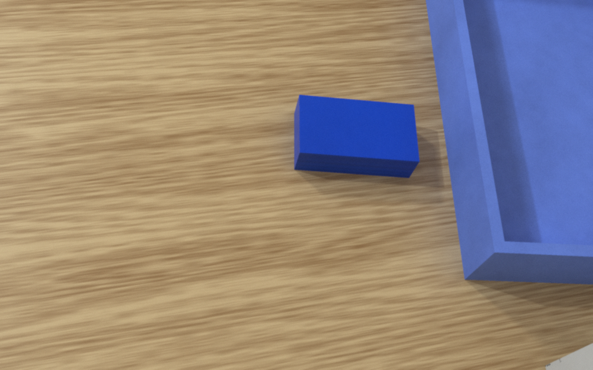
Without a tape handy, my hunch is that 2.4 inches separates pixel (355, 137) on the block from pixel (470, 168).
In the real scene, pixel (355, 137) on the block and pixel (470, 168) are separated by 2.8 inches, point to point.
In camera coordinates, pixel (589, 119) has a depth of 18.6 inches.
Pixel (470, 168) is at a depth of 15.9 inches.
